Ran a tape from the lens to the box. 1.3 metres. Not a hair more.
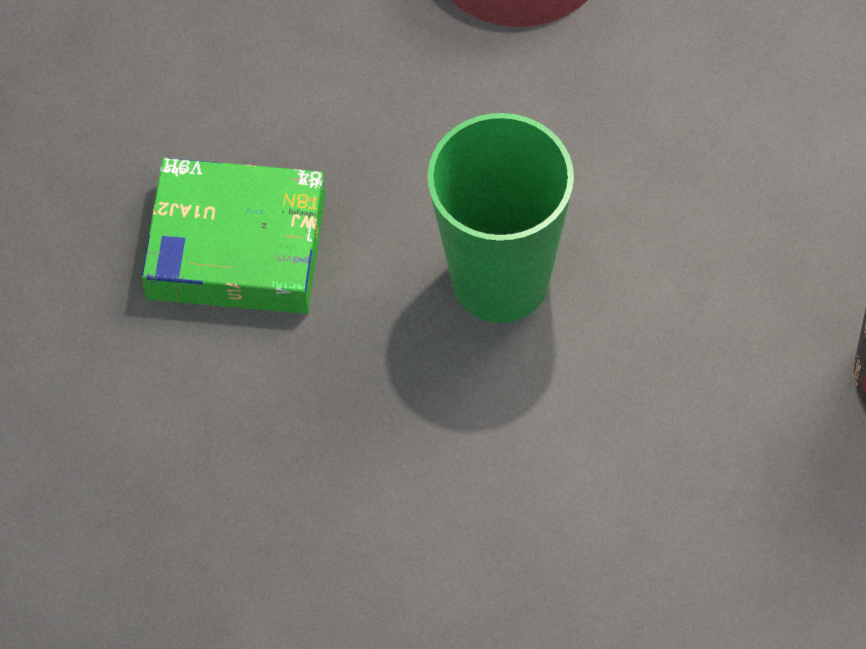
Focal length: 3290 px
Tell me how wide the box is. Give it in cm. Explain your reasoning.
Depth ≈ 130.0 cm (given)
Endpoints: (150, 227), (318, 243)
Span in the image = √((318 − 150)² + (243 − 227)²) = 169 px
Real span = depth × span in the image / focal length = 130.0 × 169 / 3290 = 6.7 cm
